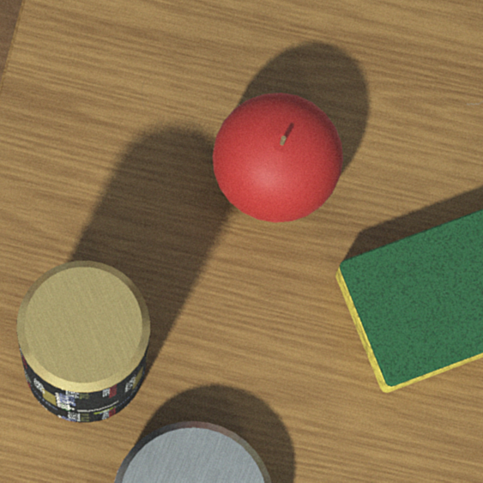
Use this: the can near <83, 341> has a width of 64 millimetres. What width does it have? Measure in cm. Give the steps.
Physical size ≈ 6.4 cm (given)
No estimate is needed, so the answer is 6.4 cm.
